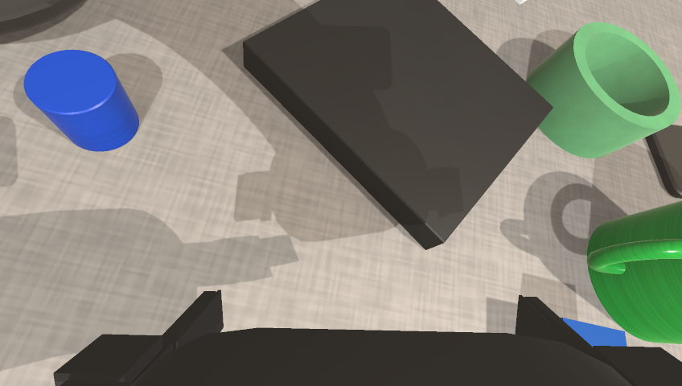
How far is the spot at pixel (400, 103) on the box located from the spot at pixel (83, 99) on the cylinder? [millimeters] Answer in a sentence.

A straight line from the spot at pixel (400, 103) on the box to the spot at pixel (83, 99) on the cylinder would be 171 millimetres long.

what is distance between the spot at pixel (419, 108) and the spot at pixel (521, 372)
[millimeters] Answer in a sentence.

A straight line from the spot at pixel (419, 108) to the spot at pixel (521, 372) would be 198 millimetres long.

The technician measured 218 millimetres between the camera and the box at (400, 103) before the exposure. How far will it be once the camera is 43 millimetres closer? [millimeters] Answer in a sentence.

Going by the figure you gave, it's 175 millimetres.

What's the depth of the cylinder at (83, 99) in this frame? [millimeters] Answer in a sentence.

The distance between the lens and the cylinder at (83, 99) is 154 millimetres.

